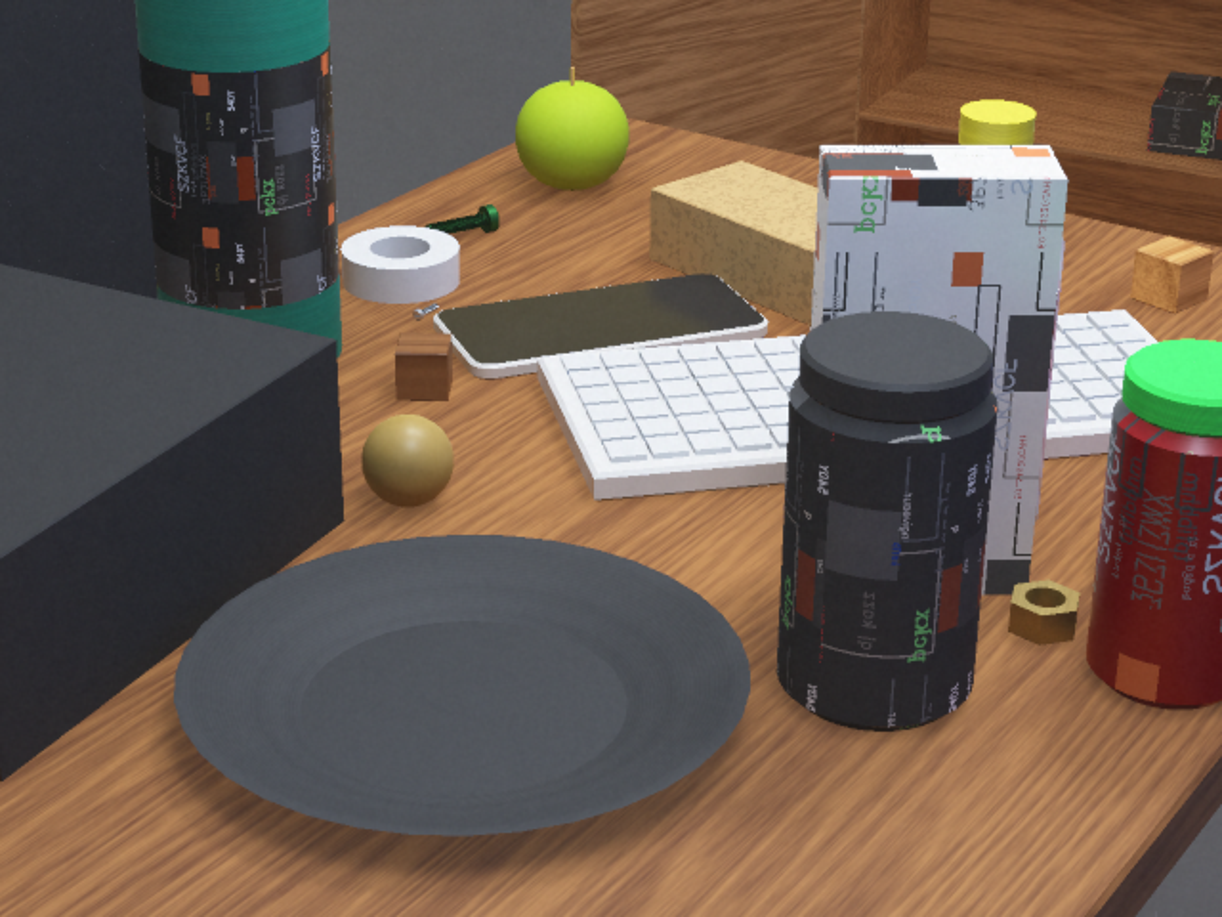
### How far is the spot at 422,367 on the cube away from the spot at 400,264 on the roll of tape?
127 mm

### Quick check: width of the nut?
26 mm

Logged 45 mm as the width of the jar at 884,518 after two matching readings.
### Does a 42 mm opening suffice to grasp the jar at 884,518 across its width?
No

